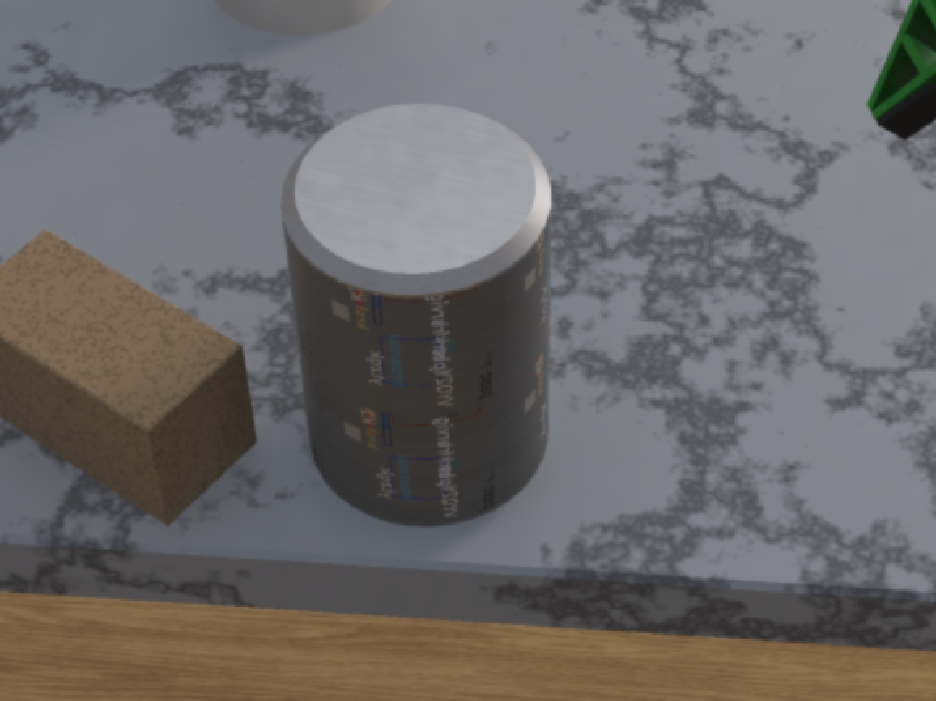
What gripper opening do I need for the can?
approx. 0.071 m
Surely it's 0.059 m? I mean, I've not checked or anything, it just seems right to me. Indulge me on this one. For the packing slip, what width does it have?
approx. 0.071 m
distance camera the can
approx. 0.577 m
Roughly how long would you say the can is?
approx. 0.125 m
